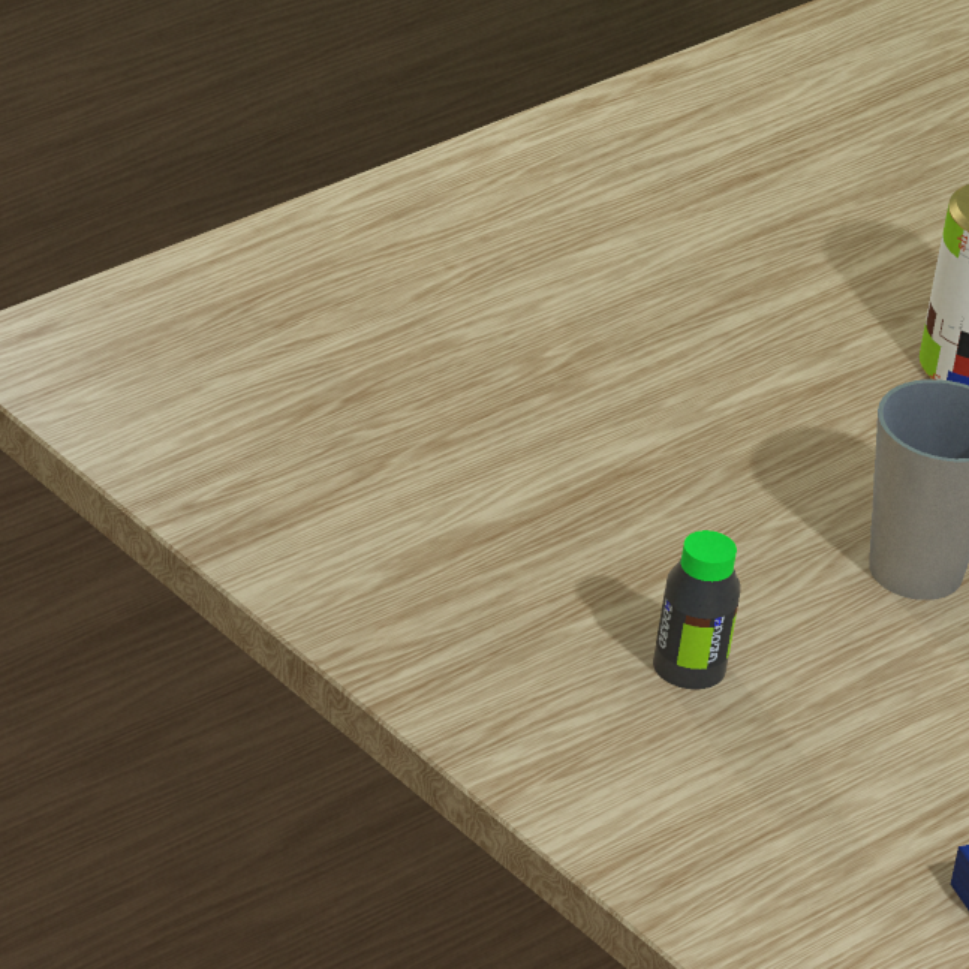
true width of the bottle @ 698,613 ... 4 centimetres.
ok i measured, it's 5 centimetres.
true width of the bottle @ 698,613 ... 5 centimetres.
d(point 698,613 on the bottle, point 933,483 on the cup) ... 20 centimetres.
